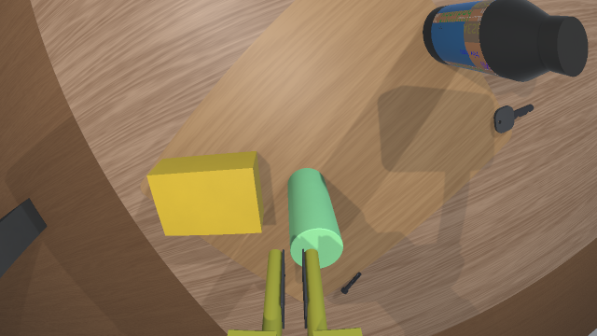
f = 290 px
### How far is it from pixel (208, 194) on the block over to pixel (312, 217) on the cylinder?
9 centimetres.

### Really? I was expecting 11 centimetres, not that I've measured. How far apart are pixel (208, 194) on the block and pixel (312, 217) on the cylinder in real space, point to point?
9 centimetres.

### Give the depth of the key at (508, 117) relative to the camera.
23 centimetres.

